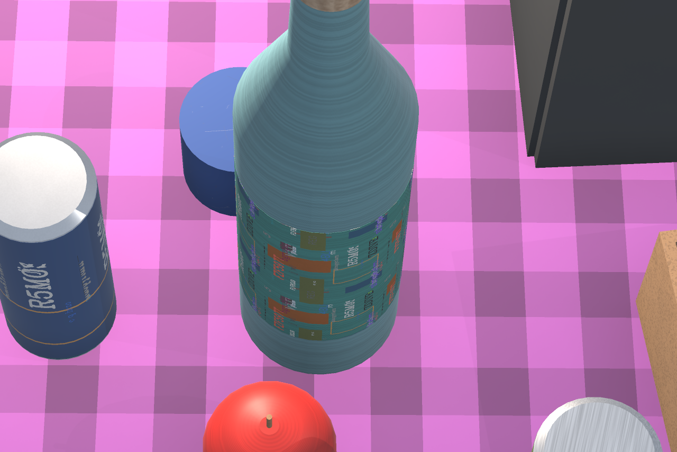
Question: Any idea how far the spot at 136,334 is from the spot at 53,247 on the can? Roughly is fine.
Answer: Approximately 5 inches.

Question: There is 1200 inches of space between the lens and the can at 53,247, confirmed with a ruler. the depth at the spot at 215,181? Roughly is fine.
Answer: Approximately 41 inches.

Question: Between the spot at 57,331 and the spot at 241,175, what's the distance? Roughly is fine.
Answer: Approximately 6 inches.

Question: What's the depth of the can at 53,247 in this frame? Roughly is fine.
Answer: It looks closer to 37 inches, so I'd double-check that 1200 inches.

